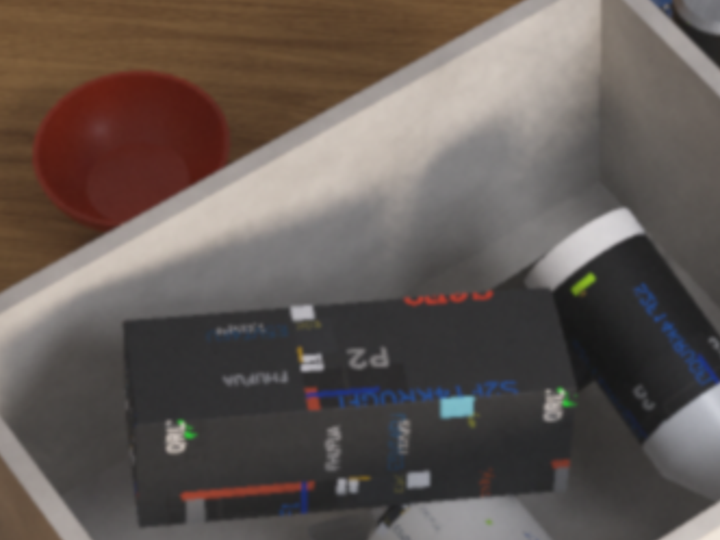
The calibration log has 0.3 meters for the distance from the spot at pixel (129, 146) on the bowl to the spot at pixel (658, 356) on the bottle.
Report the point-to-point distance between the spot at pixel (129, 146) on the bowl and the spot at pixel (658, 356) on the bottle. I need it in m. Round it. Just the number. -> 0.3
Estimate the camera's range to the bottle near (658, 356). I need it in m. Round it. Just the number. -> 1.2
